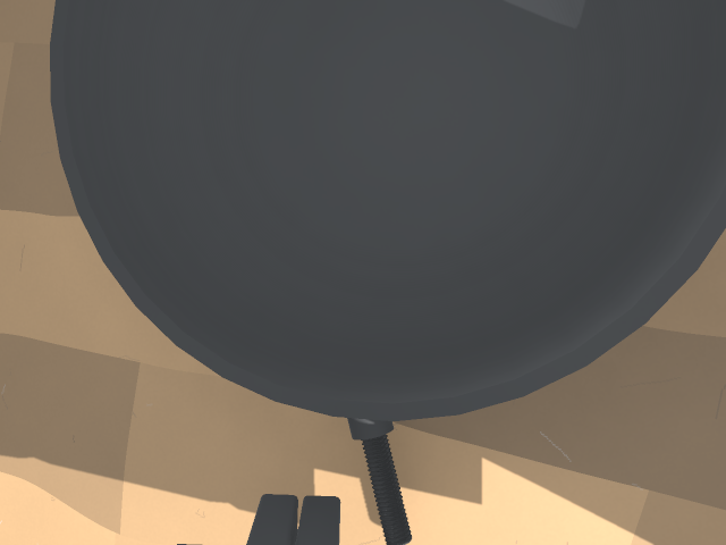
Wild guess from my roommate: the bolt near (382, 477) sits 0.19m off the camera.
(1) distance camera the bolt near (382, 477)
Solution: 0.141m
